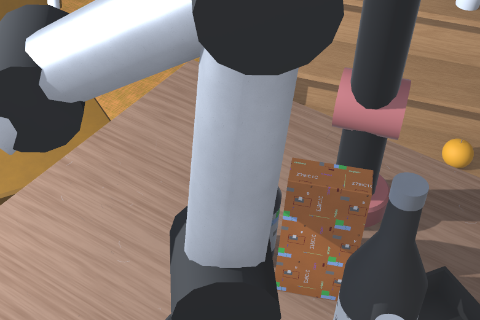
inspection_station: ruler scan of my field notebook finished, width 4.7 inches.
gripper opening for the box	3.5 inches
